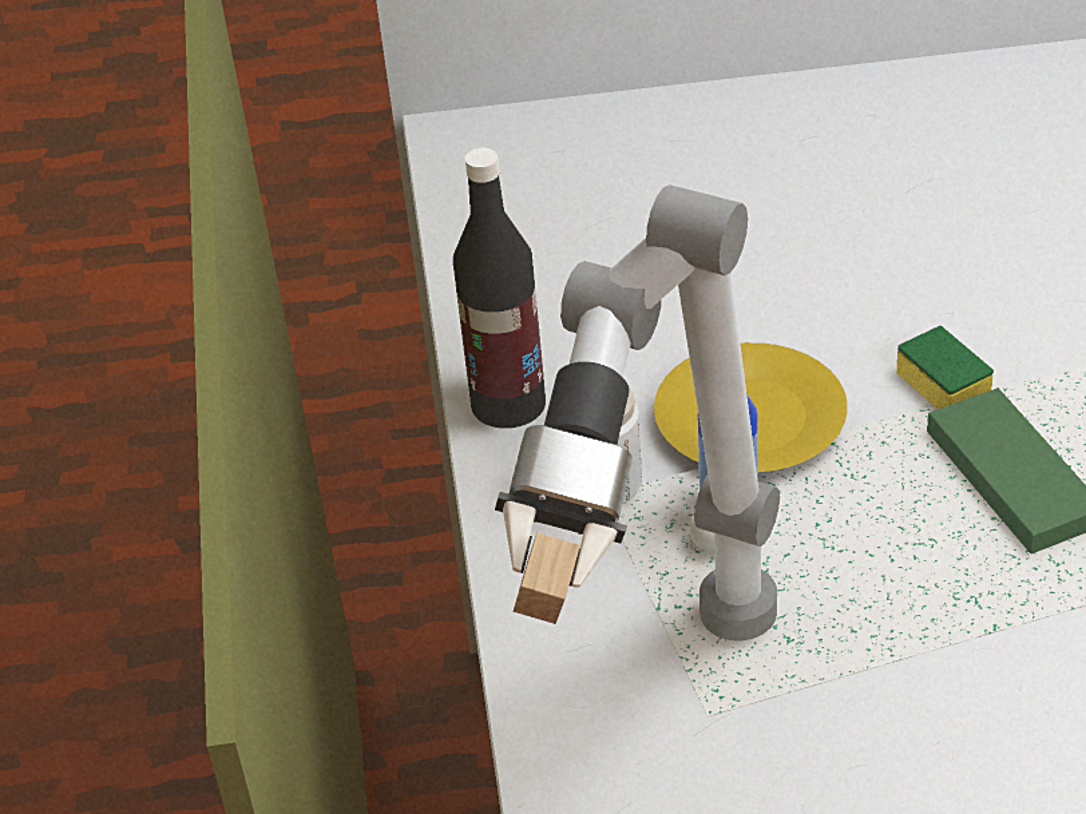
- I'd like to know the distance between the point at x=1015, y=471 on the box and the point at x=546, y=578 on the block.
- 73 cm.
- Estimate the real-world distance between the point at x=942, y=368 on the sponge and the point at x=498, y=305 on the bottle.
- 45 cm.
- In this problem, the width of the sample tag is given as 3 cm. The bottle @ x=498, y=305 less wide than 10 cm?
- Yes.
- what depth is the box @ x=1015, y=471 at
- 215 cm.
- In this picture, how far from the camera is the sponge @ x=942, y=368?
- 223 cm.
